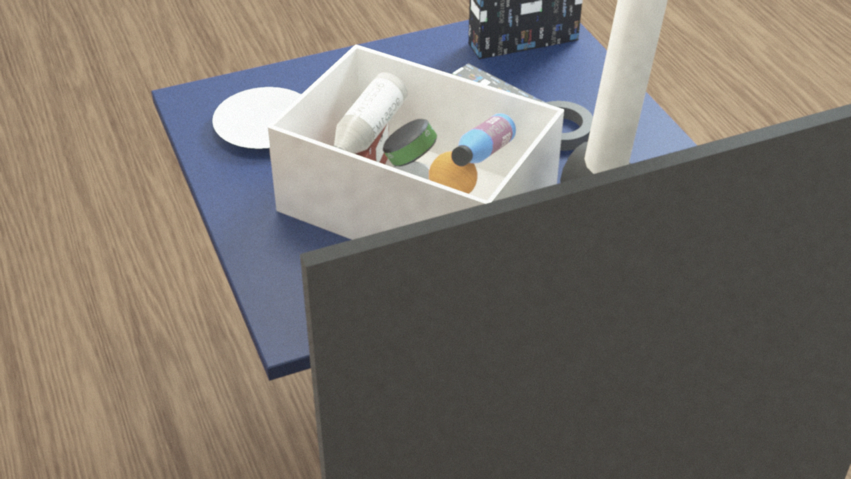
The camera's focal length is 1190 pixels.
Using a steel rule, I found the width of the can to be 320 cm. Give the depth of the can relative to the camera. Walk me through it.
320 cm can't be right, so I'll go by the picture.
True size ≈ 8.2 cm
Endpoints: (388, 157), (432, 127)
Size in the image = √((432 − 388)² + (157 − 127)²) = 53 px
Distance from the camera = focal length × true size ÷ size in the image = 1190 × 8.2 ÷ 53 = 184.1 cm
